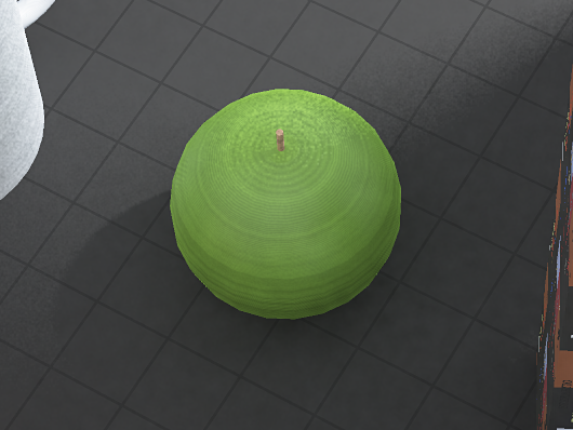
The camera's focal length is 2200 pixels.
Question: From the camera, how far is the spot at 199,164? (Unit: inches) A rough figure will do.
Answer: It's 30in away.

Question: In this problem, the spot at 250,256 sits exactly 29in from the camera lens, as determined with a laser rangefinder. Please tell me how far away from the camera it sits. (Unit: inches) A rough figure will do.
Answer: 29in, going by the figure you gave.

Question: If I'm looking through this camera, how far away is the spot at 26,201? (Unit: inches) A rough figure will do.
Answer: It's 32in away.

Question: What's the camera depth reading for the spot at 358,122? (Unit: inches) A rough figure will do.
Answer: The camera is 30in from the spot at 358,122.

